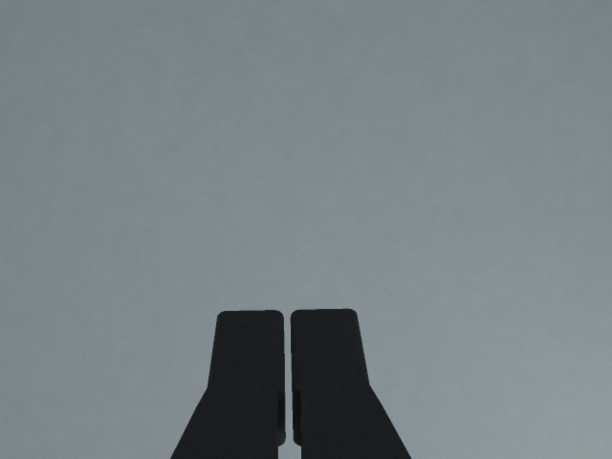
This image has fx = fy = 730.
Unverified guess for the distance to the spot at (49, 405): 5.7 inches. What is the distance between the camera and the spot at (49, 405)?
Estimated at 6.4 inches.
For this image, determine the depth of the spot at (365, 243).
The camera is 5.7 inches from the spot at (365, 243).
